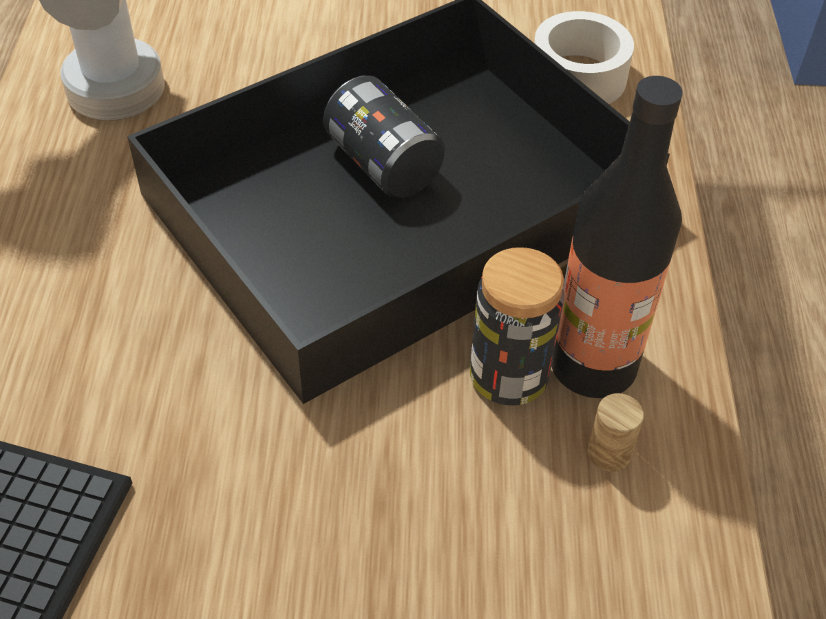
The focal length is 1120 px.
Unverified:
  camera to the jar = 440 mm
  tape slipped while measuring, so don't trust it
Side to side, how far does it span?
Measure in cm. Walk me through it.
Depth ≈ 87.5 cm
Endpoints: (475, 318), (557, 334)
Size in pixels = √((557 − 475)² + (334 − 318)²) = 84 px
Actual size = depth × size in pixels ÷ focal length = 87.5 × 84 ÷ 1120 = 6.6 cm
